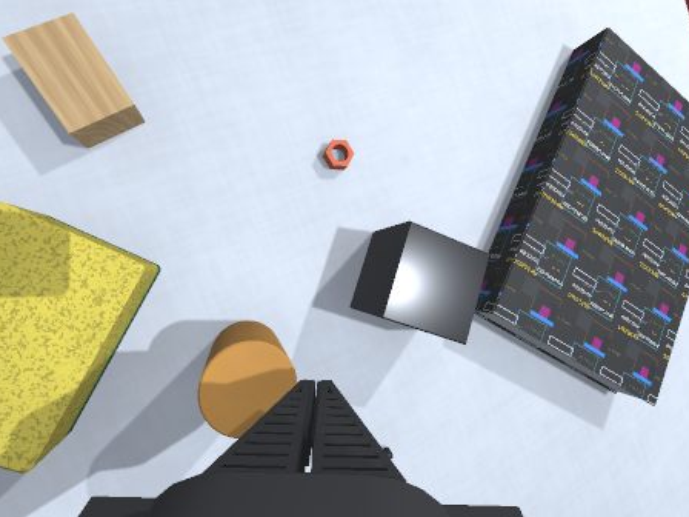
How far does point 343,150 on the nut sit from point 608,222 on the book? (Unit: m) 0.197 meters
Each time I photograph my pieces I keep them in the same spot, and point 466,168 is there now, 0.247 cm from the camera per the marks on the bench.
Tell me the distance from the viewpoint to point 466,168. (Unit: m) It looks closer to 0.247 meters, so I'd double-check that 0.247 cm.
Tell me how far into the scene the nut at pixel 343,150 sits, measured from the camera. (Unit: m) 0.216 meters
